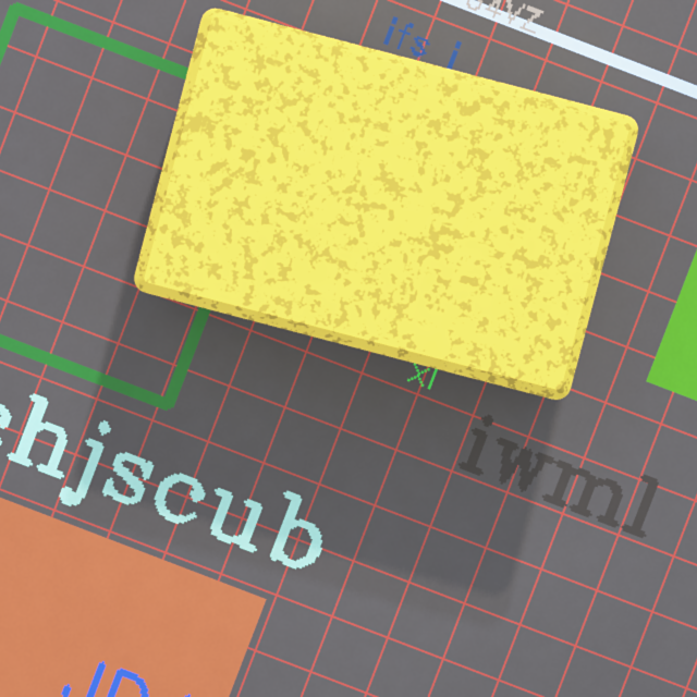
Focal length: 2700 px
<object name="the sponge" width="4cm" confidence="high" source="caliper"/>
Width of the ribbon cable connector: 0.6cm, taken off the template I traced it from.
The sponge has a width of 4cm.
